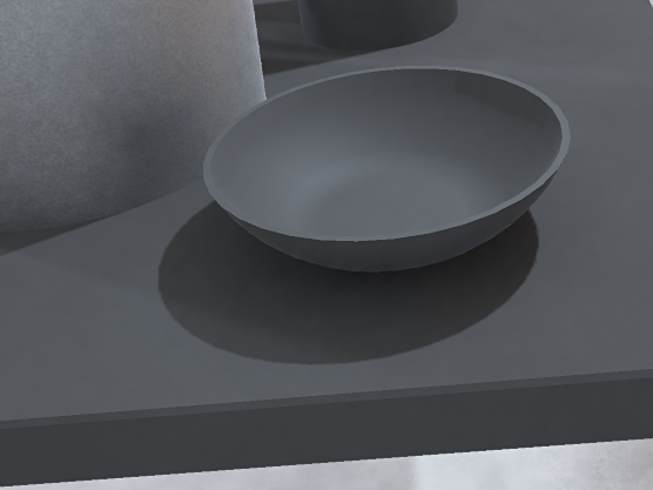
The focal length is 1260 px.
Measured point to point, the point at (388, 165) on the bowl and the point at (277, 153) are 4.9 cm apart.
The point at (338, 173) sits 54.1 cm from the camera.
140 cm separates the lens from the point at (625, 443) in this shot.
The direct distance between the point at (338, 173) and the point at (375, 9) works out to 15 cm.
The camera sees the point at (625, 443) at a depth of 140 cm.
